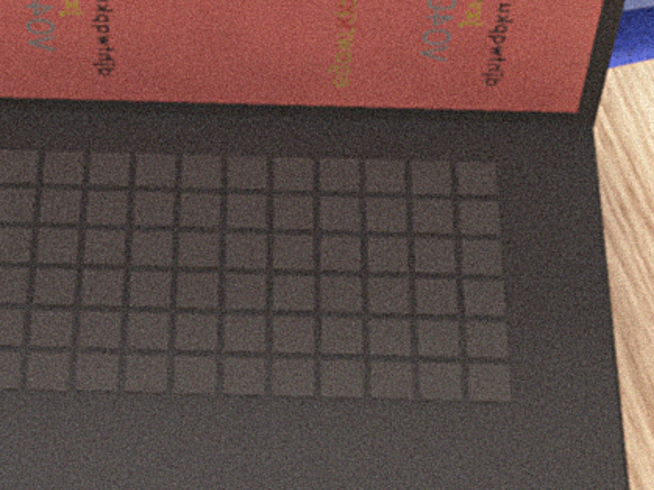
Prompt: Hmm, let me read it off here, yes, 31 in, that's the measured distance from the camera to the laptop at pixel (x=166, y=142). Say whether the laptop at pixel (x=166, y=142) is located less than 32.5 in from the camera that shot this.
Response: yes

